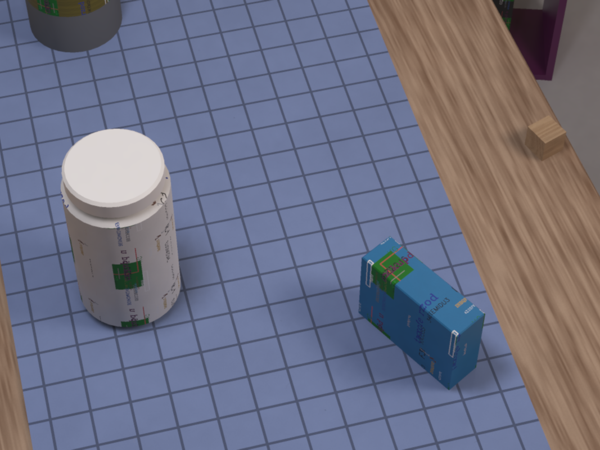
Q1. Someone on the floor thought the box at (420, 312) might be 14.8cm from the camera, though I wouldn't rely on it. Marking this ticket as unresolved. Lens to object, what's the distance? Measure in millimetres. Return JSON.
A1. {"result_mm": 1014}

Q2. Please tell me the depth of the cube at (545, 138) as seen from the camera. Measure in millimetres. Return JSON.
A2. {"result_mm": 1164}

